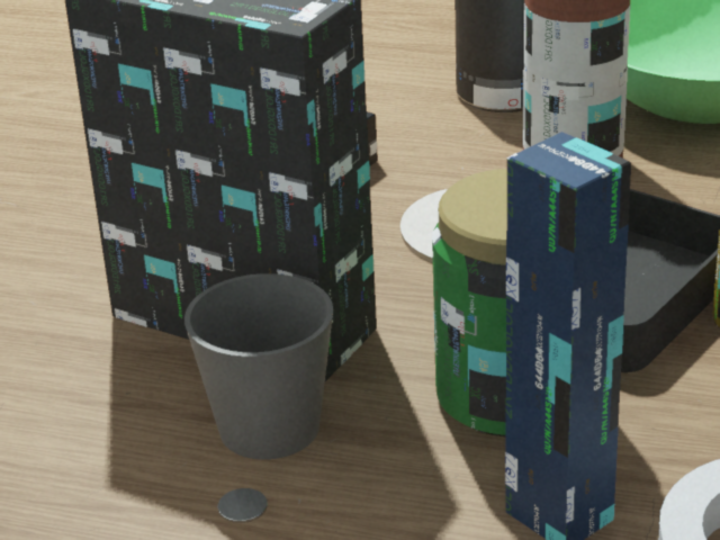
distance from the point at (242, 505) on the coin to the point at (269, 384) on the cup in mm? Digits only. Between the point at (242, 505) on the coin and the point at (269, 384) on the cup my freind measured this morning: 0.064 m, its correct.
64
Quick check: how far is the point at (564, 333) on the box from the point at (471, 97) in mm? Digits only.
500
